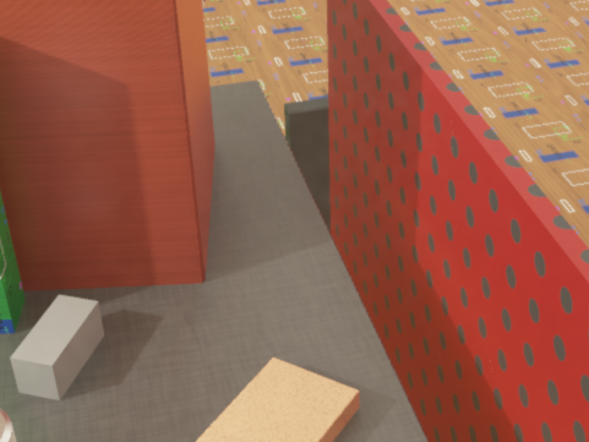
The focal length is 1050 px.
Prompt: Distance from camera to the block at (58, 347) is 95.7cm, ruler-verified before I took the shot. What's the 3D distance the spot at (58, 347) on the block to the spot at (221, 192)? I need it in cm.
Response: 34.6cm

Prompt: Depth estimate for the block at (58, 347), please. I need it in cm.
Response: 95.7cm

